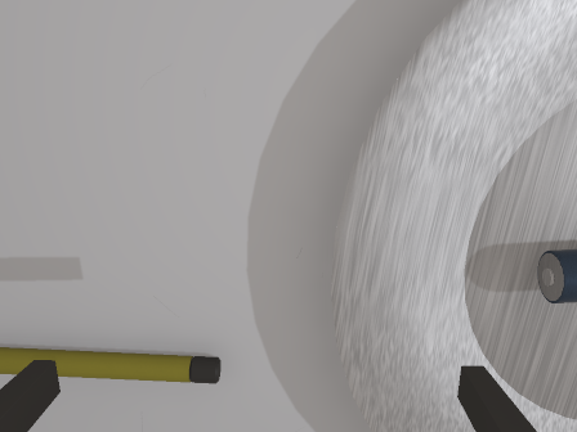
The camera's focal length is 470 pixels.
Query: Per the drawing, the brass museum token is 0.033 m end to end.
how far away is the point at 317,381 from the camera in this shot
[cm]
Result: Approximately 21.1 centimeters.
